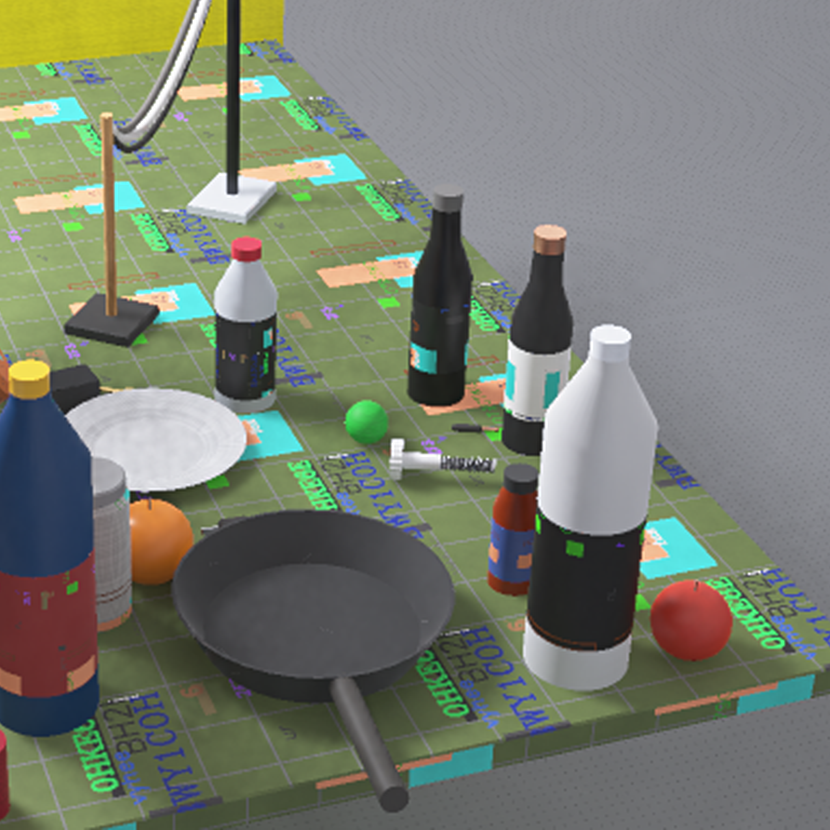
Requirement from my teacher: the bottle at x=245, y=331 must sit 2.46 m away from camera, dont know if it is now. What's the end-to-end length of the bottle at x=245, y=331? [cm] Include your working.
Distance from the camera ~ 197.3 cm
Opposite edges: (245, 238), (245, 411)
Apparent span = 411 - 238 = 173 px
Focal length ~ 1970 px
Physical span = distance from the camera * apparent span / focal length = 197.3 * 173 / 1970 = 17.3 cm
